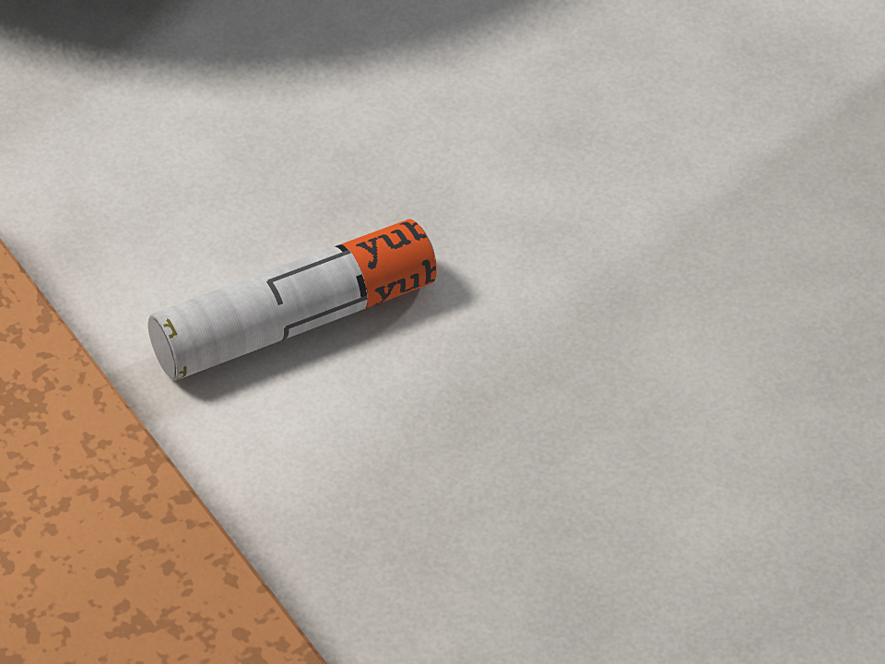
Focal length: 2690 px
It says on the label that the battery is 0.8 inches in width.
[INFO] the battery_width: 0.8 inches.
